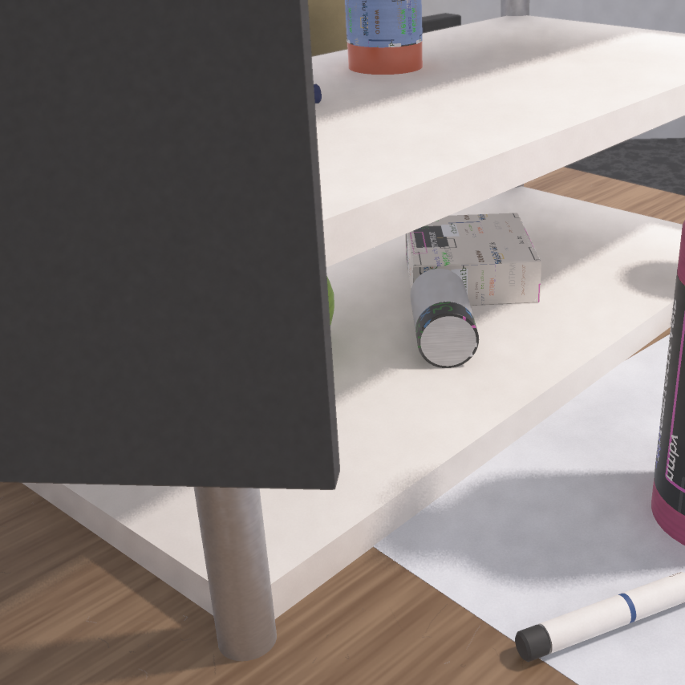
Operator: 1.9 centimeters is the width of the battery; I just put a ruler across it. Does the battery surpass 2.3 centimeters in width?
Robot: No
